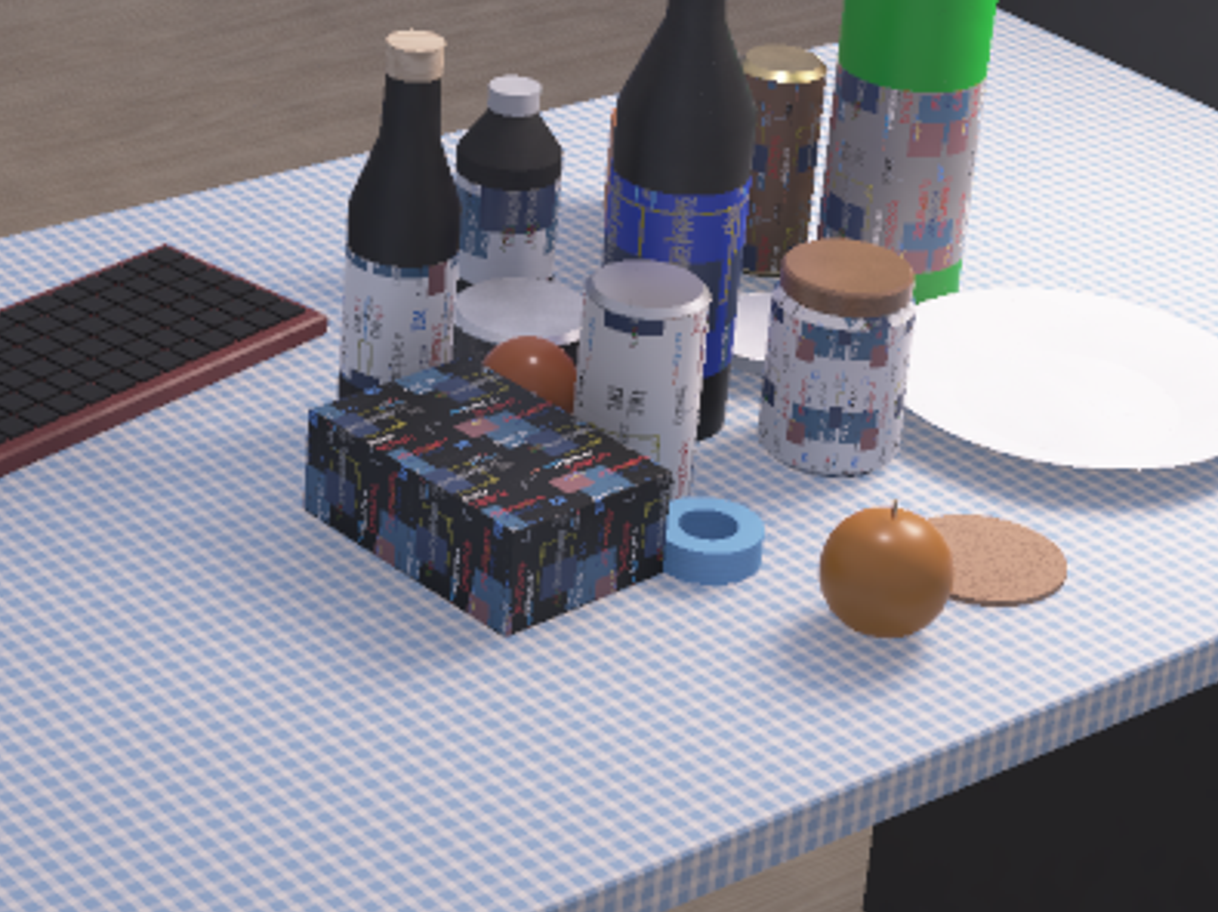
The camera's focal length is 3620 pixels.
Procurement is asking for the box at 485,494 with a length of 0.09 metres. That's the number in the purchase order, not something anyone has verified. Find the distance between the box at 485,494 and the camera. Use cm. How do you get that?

Physical size ≈ 18.5 cm
Opposite edges: (324, 403), (637, 582)
Size in the image = √((637 - 324)² + (582 - 403)²) = 361 px
Distance = focal length · physical size / size in the image = 3620 · 18.5 / 361 = 185.5 cm
